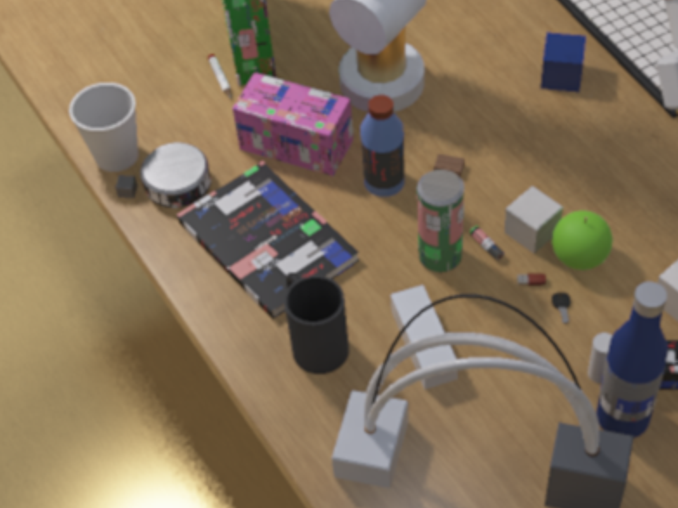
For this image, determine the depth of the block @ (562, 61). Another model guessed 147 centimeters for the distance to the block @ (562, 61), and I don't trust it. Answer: 170 centimeters or so.
